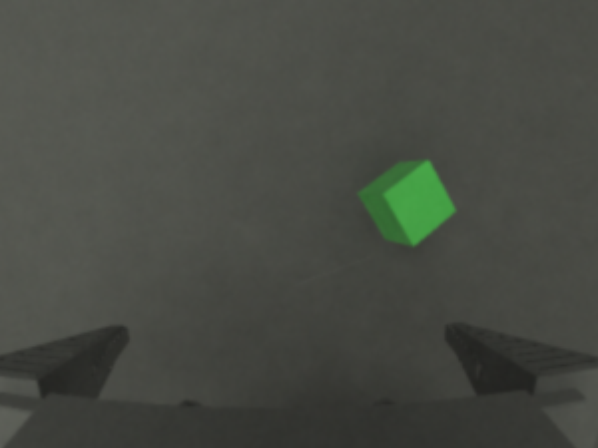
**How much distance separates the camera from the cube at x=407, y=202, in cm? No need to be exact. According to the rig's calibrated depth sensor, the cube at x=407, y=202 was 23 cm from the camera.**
23 cm

